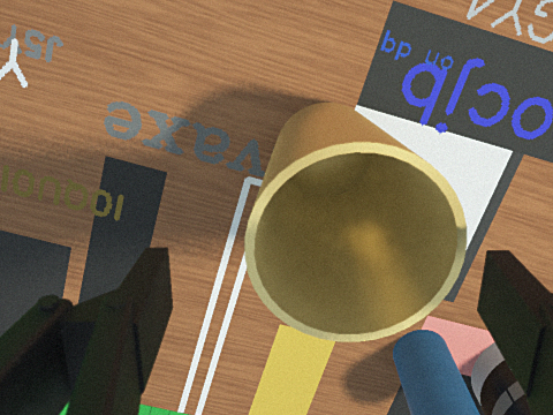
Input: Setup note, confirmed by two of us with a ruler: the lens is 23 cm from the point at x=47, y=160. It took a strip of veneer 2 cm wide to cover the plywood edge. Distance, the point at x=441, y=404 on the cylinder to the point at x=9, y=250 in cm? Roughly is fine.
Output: ~19 cm.
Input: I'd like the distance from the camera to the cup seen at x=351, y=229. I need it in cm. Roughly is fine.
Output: ~21 cm.
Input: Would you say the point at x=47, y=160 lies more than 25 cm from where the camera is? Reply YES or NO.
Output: NO.
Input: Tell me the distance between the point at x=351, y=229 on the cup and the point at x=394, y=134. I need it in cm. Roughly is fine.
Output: ~5 cm.
